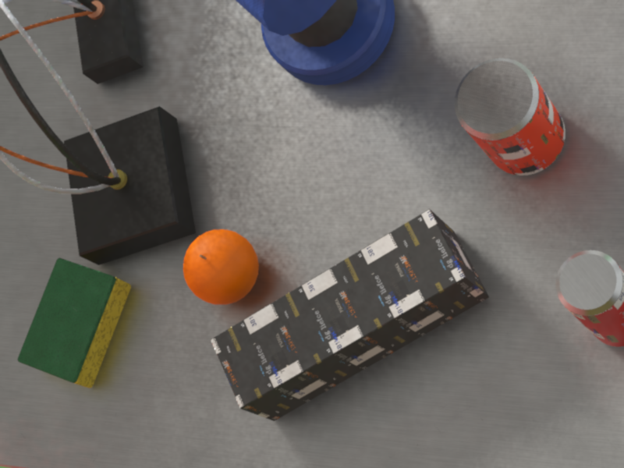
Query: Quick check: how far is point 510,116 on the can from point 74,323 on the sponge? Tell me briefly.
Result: Around 48 centimetres.
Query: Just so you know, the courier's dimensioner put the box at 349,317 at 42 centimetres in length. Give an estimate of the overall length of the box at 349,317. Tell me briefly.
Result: 42 centimetres end to end.
